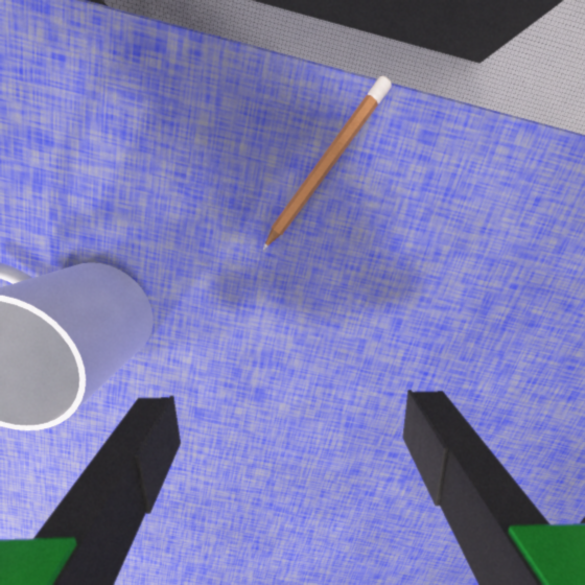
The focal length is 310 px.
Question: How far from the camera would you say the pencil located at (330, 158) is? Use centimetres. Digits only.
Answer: 20

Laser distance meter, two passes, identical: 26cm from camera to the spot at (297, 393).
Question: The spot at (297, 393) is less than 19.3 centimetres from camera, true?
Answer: No.

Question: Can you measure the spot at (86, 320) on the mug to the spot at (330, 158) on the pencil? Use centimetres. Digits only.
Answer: 17.6

